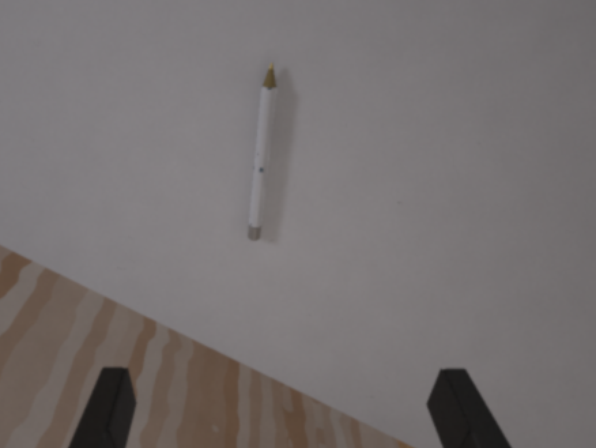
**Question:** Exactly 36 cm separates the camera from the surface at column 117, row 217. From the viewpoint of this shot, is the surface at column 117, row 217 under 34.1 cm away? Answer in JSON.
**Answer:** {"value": false}

